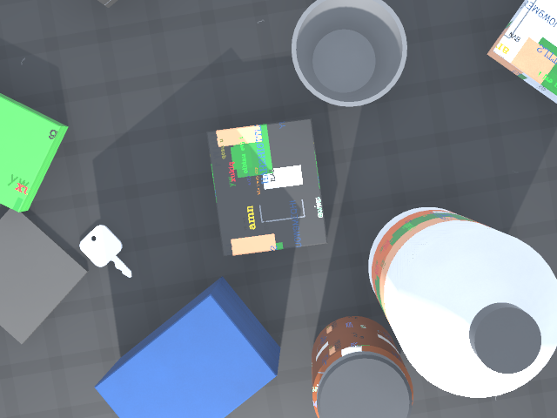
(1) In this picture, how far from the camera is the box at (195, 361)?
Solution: 69 cm
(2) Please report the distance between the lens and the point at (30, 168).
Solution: 75.9 cm
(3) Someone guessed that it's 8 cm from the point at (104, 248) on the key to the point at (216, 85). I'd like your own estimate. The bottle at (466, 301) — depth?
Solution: 50.3 cm
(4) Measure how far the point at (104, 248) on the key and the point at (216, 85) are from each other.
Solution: 14.5 cm
